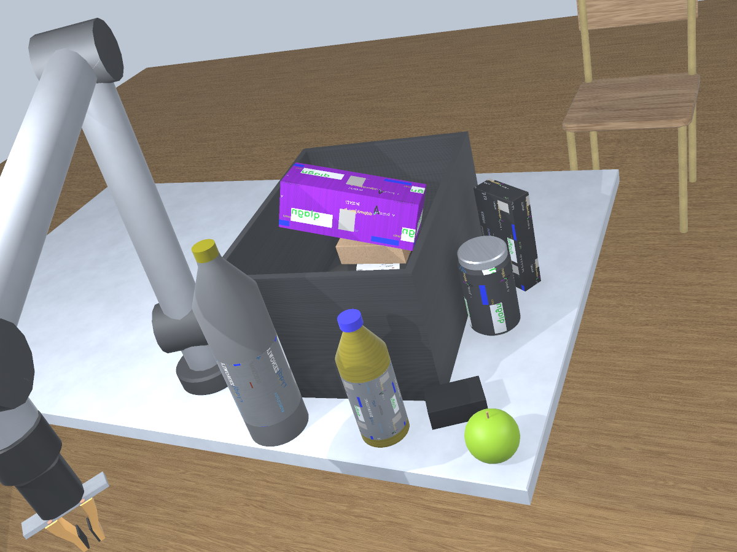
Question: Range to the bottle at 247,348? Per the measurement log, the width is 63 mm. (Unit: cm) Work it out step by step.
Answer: True size ≈ 6.3 cm (as stated)
Edges: (213, 354), (274, 328)
Apparent size = √((274 - 213)² + (354 - 328)²) = 66 px
Focal length ≈ 750 px
Distance = focal length · true size / apparent size = 750 · 6.3 / 66 = 71.6 cm
